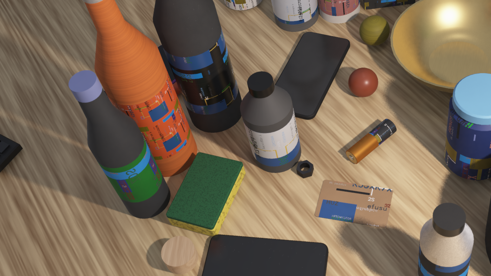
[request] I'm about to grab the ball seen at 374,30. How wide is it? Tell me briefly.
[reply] Probably around 4.1 cm.
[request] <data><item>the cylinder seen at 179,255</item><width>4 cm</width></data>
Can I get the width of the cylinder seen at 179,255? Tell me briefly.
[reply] It's 4 cm.
